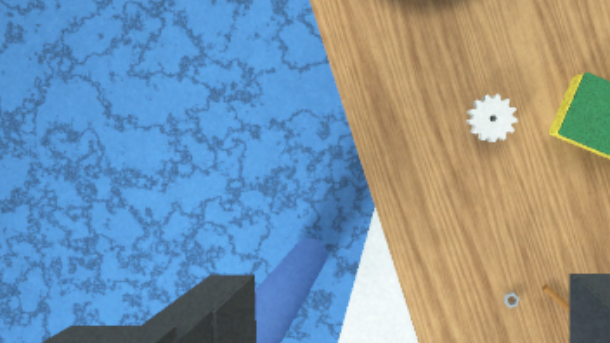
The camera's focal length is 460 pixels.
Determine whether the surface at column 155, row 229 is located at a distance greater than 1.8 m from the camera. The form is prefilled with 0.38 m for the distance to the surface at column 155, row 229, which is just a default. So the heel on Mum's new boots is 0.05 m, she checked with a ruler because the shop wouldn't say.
No.
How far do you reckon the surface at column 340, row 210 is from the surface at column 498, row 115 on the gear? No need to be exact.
0.83 m.
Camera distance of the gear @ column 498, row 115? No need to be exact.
0.39 m.
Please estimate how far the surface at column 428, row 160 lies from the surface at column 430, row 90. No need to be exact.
0.06 m.
